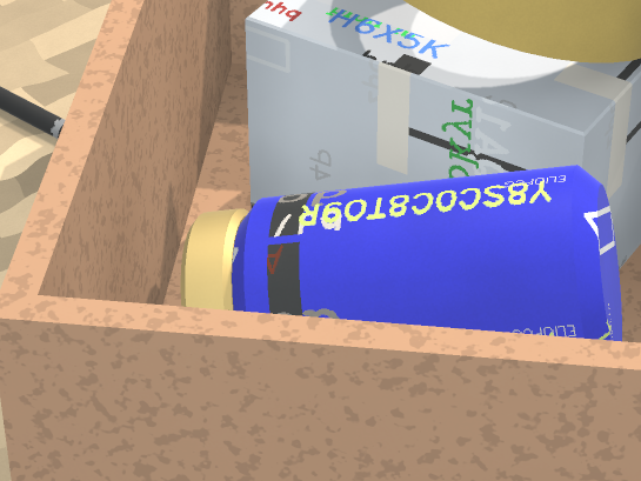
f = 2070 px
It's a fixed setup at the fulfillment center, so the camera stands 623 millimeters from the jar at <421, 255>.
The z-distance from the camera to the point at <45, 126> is 842 millimeters.
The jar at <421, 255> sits 623 millimeters from the camera.
